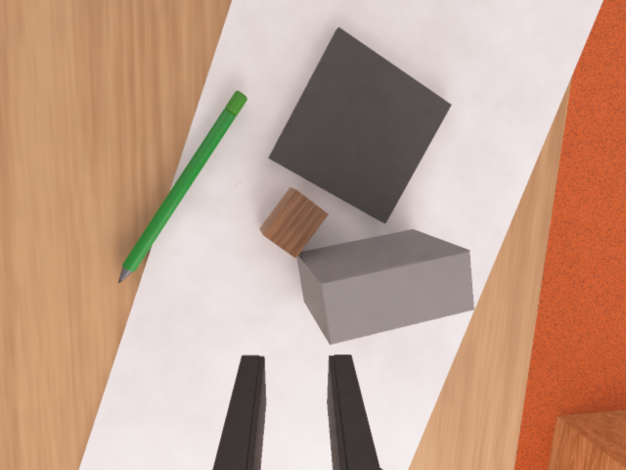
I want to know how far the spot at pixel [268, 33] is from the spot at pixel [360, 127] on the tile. 8.2 cm.
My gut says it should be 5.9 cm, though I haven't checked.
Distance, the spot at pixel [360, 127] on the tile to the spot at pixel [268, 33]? 8.2 cm.
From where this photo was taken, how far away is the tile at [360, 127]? 28.1 cm.
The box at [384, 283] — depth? 23.2 cm.
